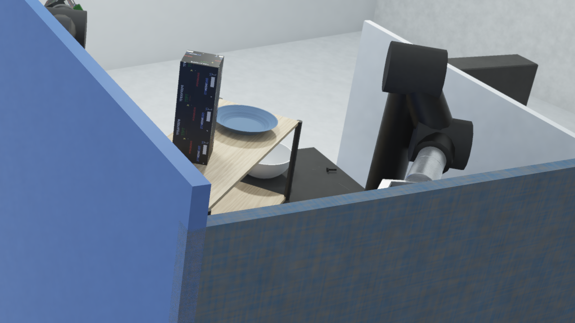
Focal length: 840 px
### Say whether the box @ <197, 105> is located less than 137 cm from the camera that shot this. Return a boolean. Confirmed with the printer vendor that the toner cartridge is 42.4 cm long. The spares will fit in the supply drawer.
False

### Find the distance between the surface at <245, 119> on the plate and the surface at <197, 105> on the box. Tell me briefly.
About 29.7 cm apart.

